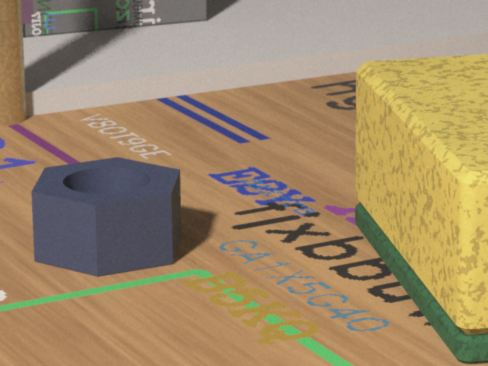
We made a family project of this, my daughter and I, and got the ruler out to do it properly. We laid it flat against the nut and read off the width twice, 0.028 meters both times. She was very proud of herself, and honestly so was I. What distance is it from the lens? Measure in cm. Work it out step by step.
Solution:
Physical size ≈ 2.8 cm, as given
Opposite edges: (33, 219), (180, 213)
Size in pixels = √((180 - 33)² + (219 - 213)²) = 147 px
Focal length ≈ 2290 px
Distance from the camera = focal length × physical size / size in pixels = 2290 × 2.8 / 147 = 43.6 cm
